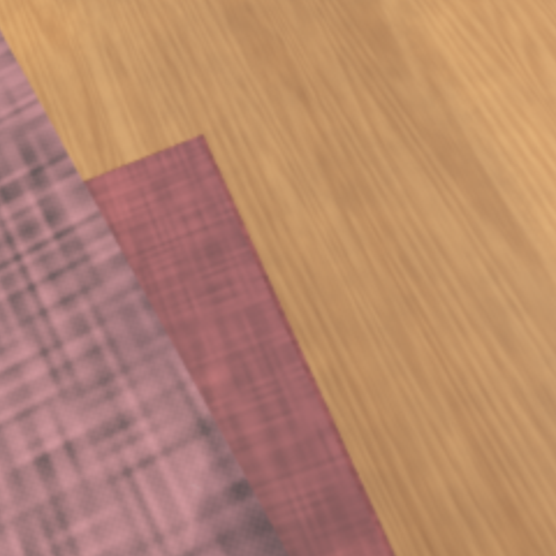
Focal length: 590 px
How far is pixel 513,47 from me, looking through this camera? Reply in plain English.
Looks like 44.9 inches.
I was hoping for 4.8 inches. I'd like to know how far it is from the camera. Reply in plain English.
I'd say 44.9 inches.
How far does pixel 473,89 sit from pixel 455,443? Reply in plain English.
roughly 22.8 inches
